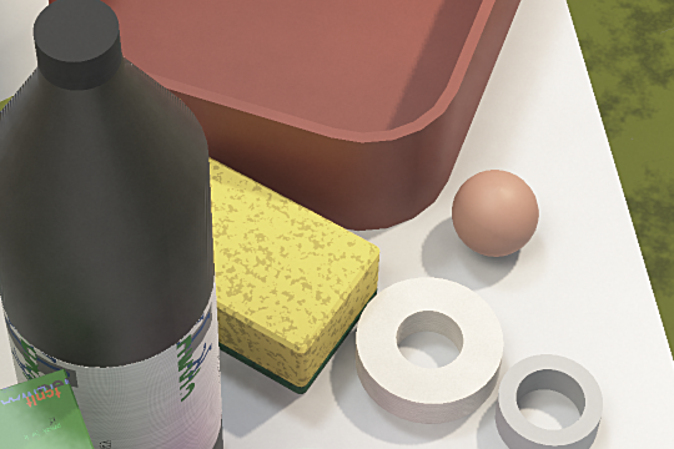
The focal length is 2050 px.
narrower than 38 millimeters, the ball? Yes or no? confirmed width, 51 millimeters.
No.
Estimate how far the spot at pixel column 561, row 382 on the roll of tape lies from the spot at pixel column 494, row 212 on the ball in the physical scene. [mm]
~106 millimeters.
